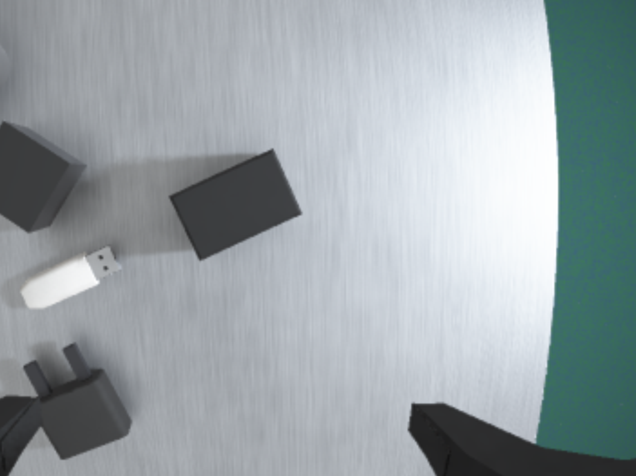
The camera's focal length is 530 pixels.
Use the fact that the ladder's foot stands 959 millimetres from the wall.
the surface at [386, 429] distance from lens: 262 millimetres
